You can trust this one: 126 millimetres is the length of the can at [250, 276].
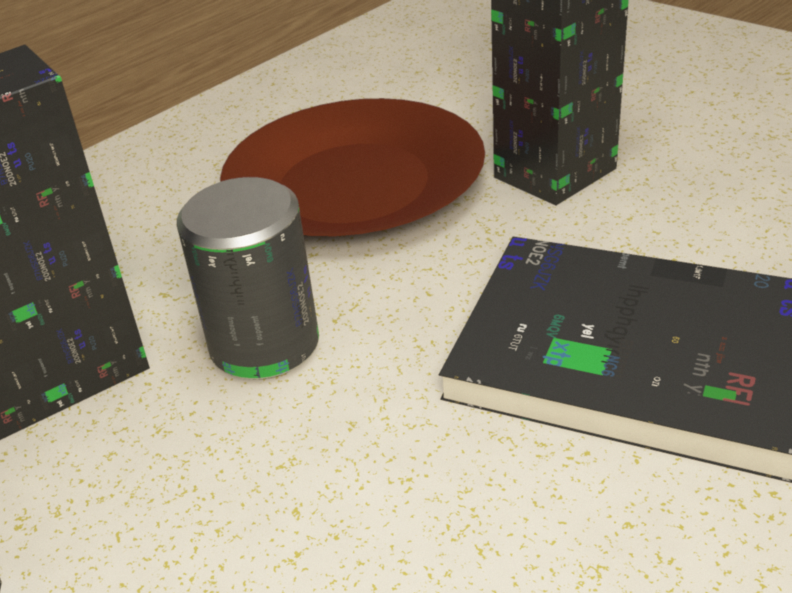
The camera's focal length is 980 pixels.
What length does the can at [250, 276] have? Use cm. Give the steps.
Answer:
Physical size = 12.6 cm, as given
So the length is 12.6 cm.
